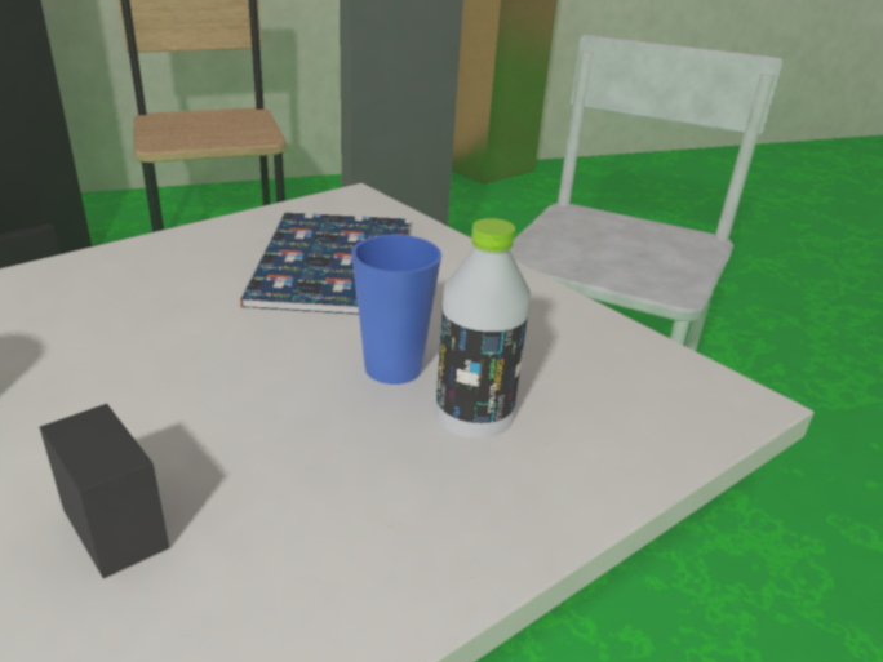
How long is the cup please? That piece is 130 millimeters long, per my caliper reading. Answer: 130 millimeters
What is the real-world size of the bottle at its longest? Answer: ~175 millimeters
